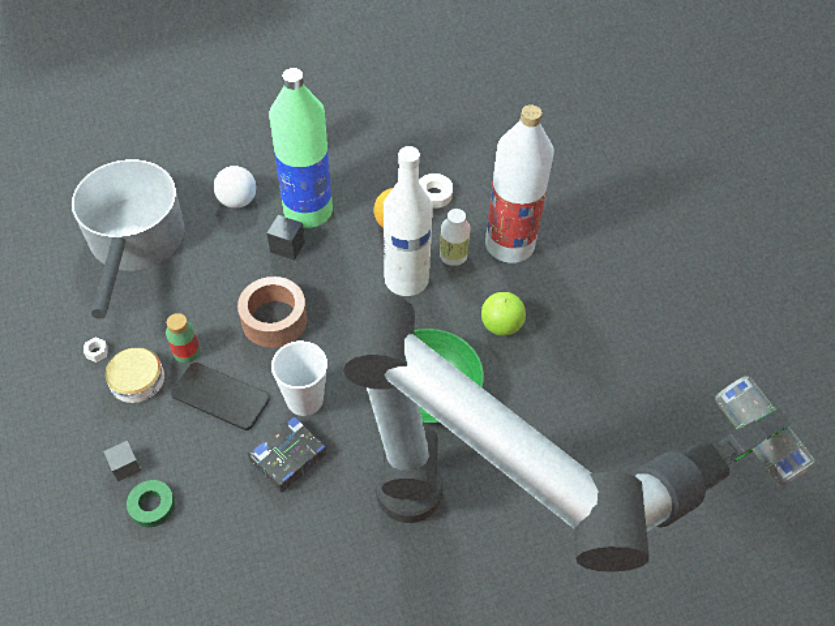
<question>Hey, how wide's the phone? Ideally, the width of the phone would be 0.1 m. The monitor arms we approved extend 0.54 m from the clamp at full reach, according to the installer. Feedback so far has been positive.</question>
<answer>0.07 m</answer>
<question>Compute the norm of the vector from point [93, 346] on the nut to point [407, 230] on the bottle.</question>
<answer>0.54 m</answer>
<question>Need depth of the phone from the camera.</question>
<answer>1.45 m</answer>
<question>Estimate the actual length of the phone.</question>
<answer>0.14 m</answer>
